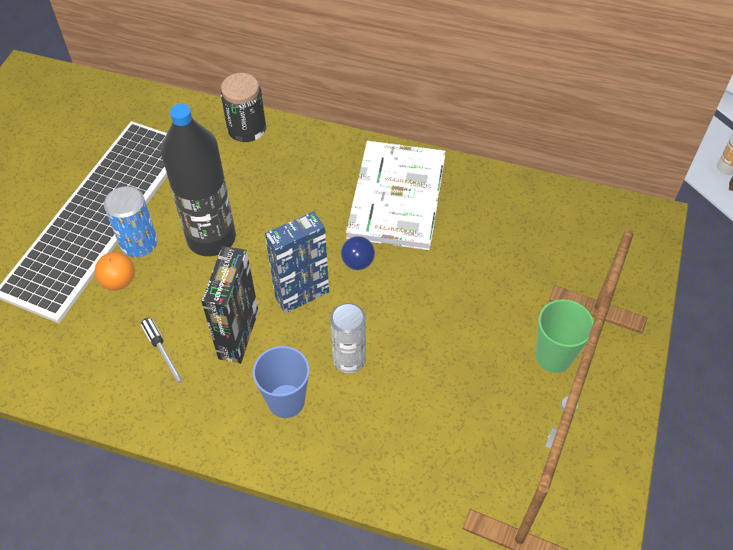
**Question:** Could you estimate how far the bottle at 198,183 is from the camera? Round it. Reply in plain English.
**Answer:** Estimated at 1.4 m.

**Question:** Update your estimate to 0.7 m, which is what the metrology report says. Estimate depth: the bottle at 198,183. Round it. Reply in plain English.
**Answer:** The camera is 0.7 m from the bottle at 198,183.

